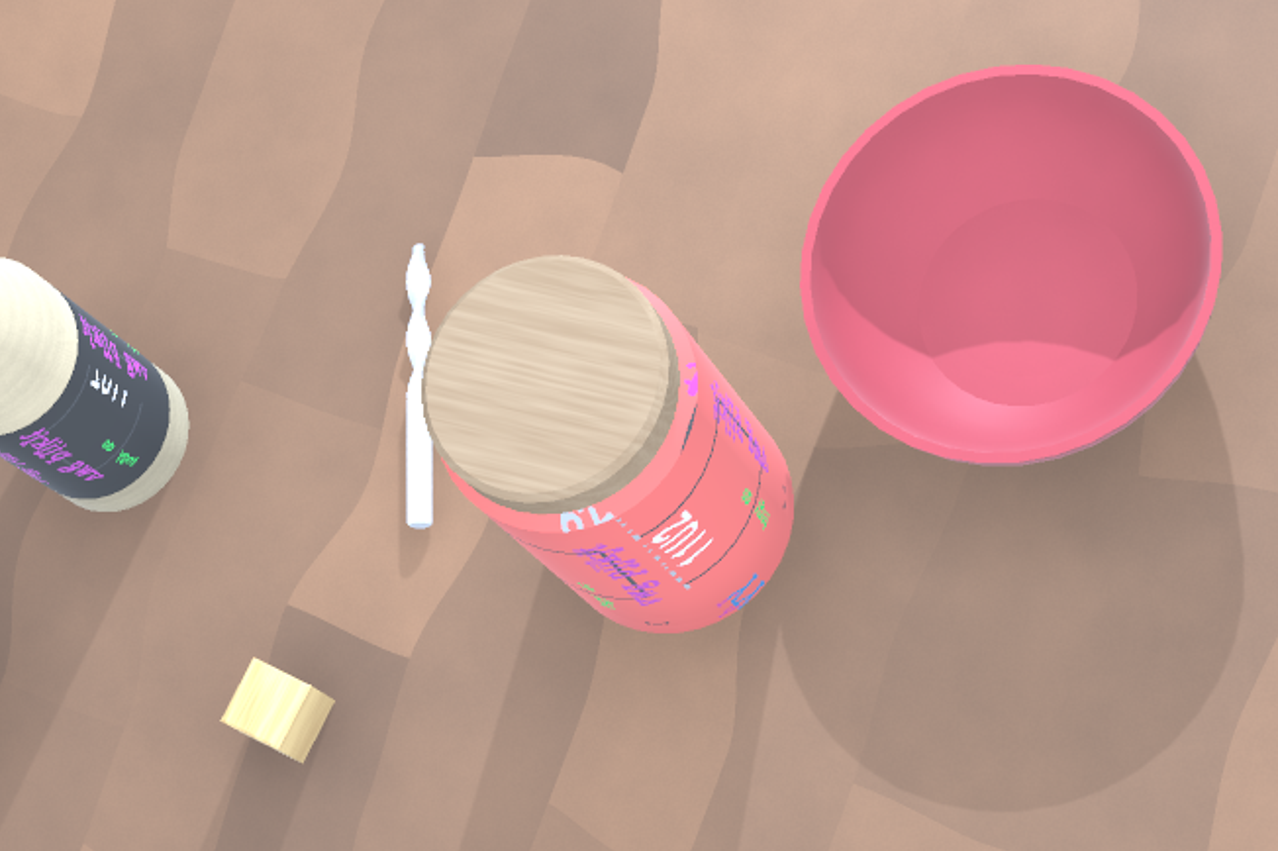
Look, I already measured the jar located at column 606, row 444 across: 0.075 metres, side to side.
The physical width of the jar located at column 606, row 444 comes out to 0.075 metres.
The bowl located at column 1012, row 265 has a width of 0.127 metres.
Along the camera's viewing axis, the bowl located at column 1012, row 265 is 1.029 metres out.
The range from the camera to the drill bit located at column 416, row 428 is 1.077 metres.
